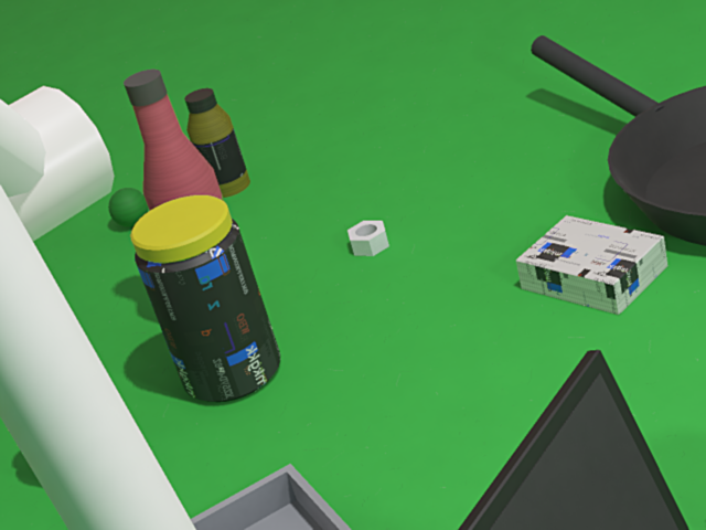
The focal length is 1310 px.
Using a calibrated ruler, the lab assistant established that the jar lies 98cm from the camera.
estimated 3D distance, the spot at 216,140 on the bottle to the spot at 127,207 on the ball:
11.1cm
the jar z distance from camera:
98cm
